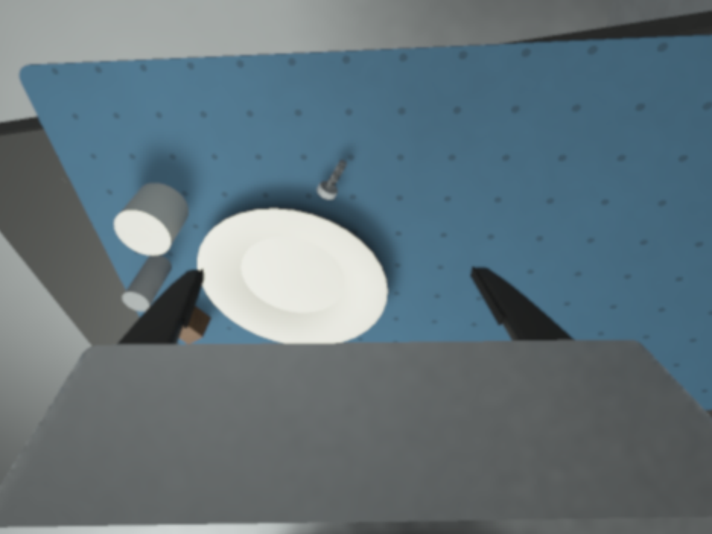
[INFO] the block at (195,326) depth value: 43 centimeters.
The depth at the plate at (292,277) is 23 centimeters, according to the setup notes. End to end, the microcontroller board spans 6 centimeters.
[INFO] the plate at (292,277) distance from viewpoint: 23 centimeters.
